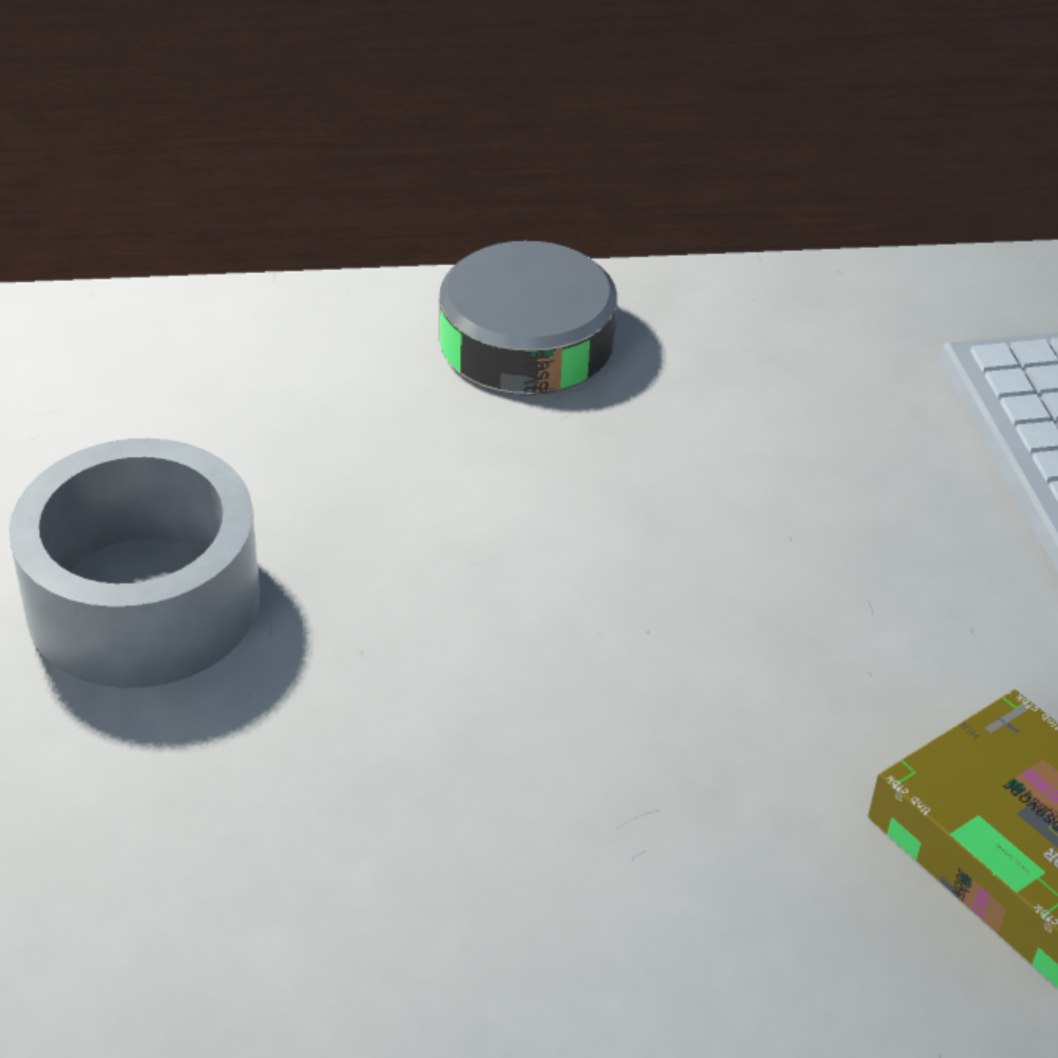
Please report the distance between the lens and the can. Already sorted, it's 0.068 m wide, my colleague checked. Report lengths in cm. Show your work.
Physical size: about 6.8 cm (your figure)
Edge pixels: (439, 318), (615, 318)
Apparent size = 615 - 439 = 176 px
Focal length: about 1890 px
Depth = focal length * physical size / apparent size = 1890 * 6.8 / 176 = 73.0 cm
